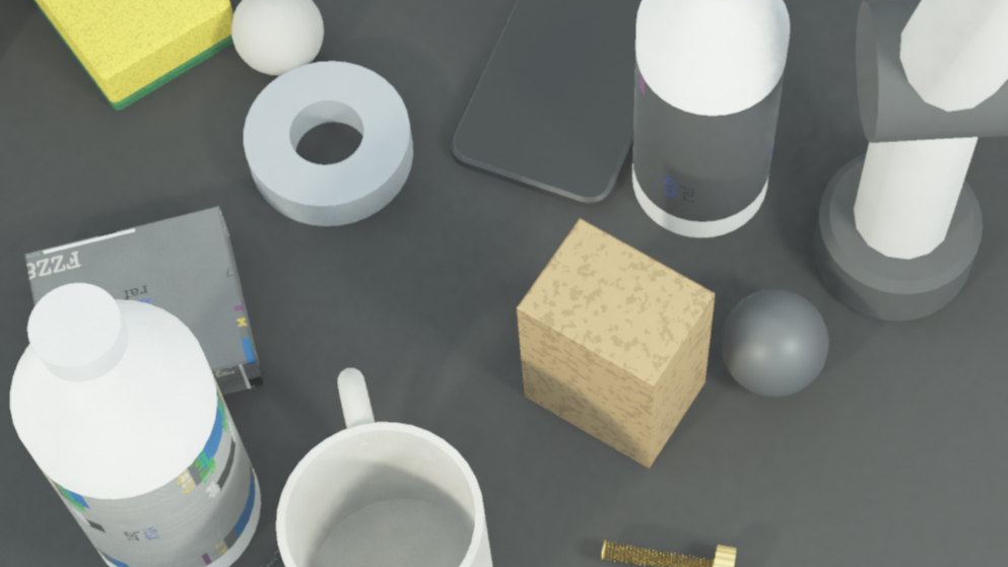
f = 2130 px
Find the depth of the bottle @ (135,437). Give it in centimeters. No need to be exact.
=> That's 73 centimetres.
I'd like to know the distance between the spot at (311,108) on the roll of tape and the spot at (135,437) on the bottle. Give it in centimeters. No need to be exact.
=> It's about 24 centimetres.
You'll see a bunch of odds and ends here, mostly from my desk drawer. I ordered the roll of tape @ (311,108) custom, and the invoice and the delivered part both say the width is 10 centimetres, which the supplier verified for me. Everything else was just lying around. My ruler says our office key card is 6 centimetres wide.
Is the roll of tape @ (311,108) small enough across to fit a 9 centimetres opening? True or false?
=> False
